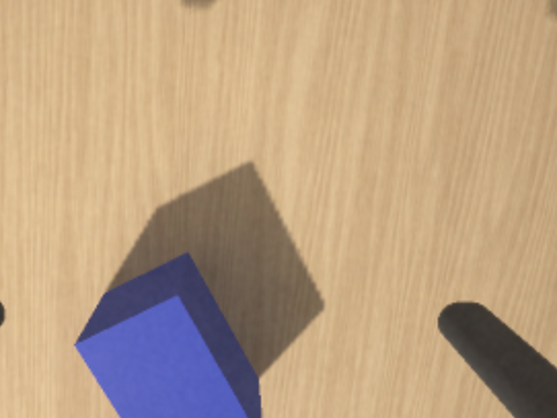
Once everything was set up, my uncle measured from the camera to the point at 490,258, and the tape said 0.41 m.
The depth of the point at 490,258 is 0.41 m.
